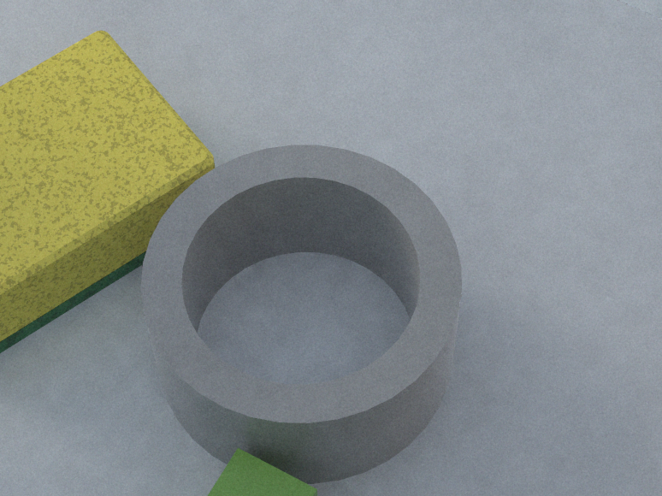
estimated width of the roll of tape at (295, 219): 10 cm.
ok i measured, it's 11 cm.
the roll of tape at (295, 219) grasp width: 11 cm.
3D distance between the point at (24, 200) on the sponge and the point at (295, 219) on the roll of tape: 10.2 cm.
